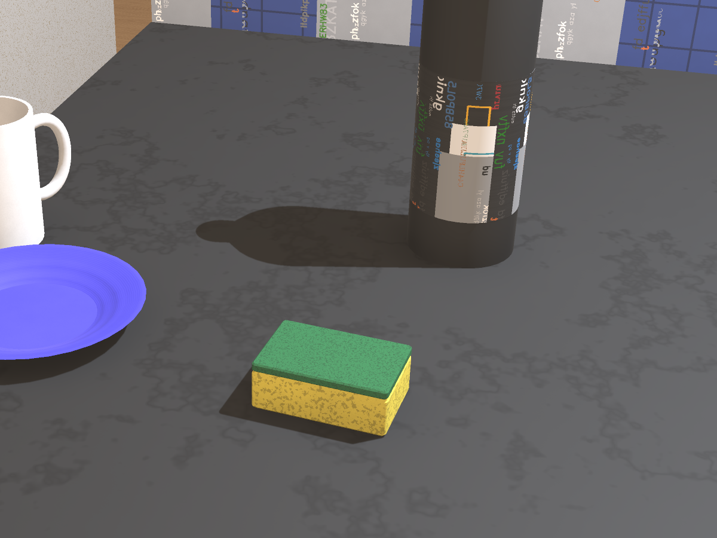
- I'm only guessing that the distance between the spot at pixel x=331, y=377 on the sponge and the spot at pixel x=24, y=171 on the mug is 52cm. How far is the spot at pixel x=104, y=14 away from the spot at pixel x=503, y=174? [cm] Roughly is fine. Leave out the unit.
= 73
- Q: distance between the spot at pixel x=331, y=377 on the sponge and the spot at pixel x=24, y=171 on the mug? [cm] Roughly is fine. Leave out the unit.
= 33
